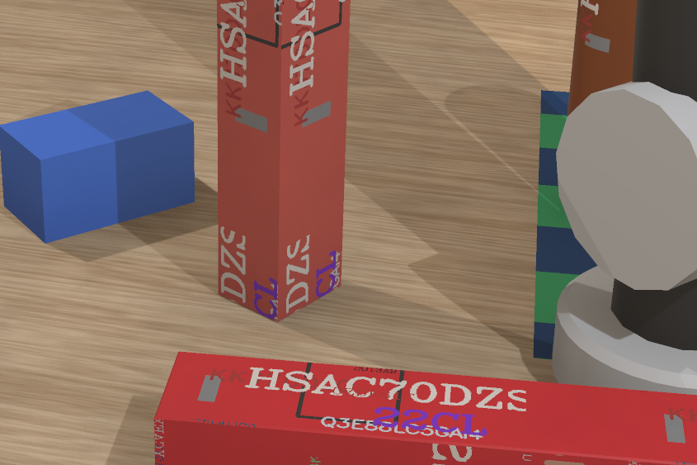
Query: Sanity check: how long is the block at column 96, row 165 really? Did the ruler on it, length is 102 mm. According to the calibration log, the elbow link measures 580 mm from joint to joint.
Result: 102 mm
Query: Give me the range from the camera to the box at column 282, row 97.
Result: 709 mm
